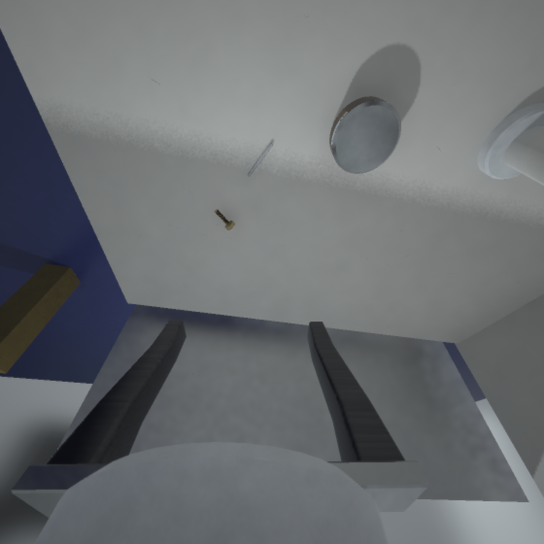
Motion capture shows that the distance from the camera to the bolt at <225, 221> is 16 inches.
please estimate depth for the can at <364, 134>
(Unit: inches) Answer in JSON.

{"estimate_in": 11.2}

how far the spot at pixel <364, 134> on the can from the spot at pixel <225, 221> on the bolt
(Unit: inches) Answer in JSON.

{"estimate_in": 9.8}

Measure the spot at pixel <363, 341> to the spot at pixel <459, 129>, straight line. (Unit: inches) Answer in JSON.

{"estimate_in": 24.7}

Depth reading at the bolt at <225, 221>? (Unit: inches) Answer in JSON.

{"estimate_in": 16}

